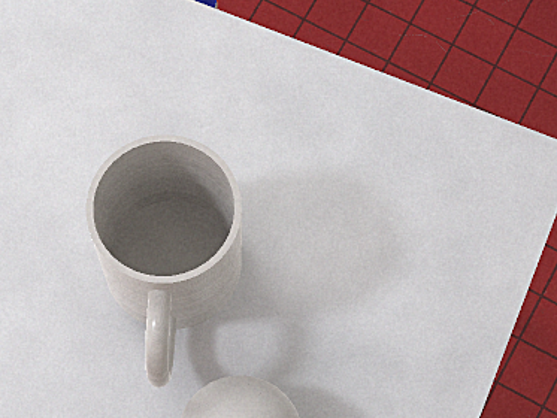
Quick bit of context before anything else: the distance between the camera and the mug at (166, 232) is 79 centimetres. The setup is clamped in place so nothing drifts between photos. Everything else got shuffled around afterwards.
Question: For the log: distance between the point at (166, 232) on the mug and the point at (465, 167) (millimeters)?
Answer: Approximately 169 mm

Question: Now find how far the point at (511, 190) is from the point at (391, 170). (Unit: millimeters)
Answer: Approximately 66 mm

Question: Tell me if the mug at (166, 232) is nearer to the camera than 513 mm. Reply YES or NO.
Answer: NO

